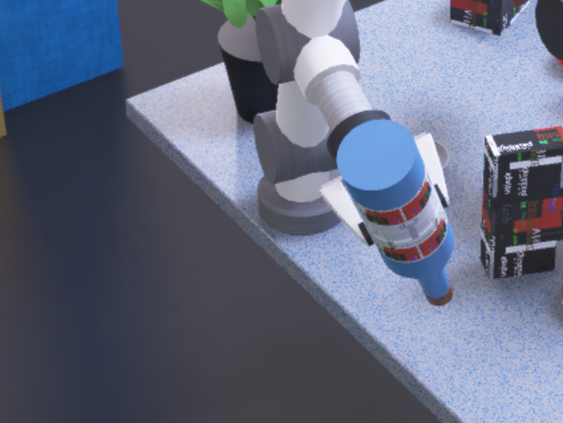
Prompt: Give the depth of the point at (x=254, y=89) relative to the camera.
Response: About 241 cm.

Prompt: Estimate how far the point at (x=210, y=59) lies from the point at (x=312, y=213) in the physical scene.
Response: That's roughly 172 cm.

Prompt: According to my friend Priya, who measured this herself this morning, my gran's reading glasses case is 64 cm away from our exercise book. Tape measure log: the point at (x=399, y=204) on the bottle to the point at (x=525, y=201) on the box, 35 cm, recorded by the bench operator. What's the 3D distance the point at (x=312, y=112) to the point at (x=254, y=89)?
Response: 25 cm

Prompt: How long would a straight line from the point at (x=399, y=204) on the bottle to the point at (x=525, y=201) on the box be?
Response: It comes to 35 cm.

